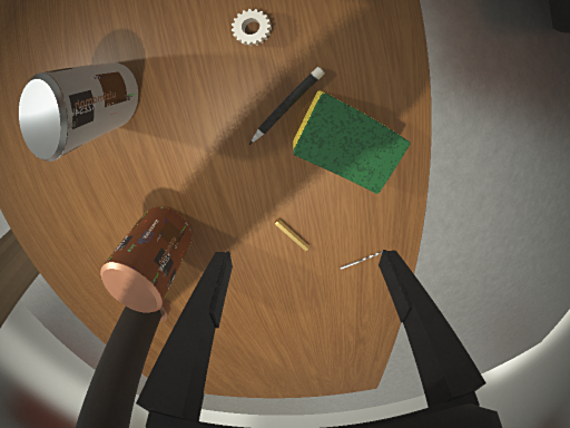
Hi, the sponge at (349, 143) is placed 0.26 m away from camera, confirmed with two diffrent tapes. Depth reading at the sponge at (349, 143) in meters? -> 0.26
